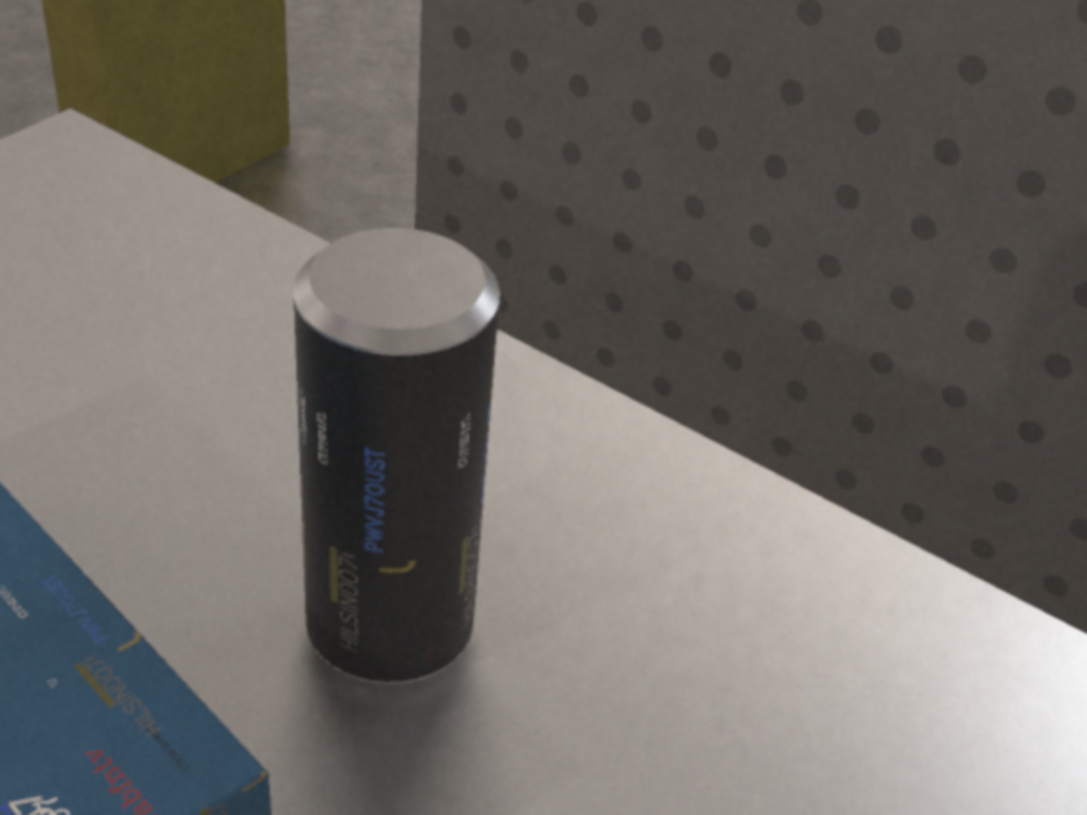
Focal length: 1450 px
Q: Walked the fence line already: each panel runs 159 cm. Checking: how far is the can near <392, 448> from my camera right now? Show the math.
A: True span ~ 5.1 cm
Edge pixels: (300, 456), (486, 456)
Apparent span = 486 - 300 = 186 px
Distance = focal length * true span / apparent span = 1450 * 5.1 / 186 = 39.8 cm
